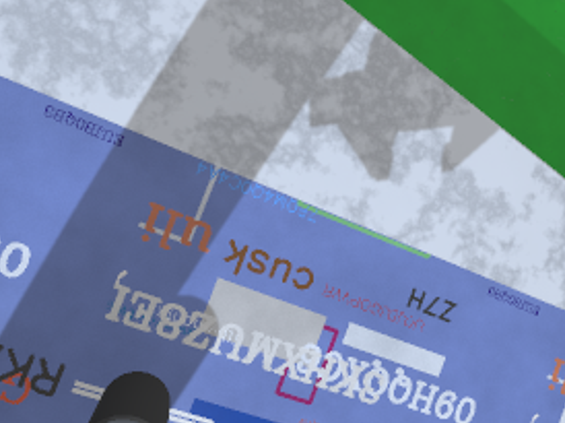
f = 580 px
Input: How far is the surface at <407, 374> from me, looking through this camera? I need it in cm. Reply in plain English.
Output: The surface at <407, 374> is at a depth of 33.1 centimeters.
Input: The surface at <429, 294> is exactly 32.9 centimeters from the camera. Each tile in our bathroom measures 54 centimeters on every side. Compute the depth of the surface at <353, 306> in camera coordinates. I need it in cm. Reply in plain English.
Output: The depth of the surface at <353, 306> is 32.2 centimeters.
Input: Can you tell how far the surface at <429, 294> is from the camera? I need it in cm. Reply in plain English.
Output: Relative to the camera, the surface at <429, 294> sits at a depth of 32.9 centimeters.
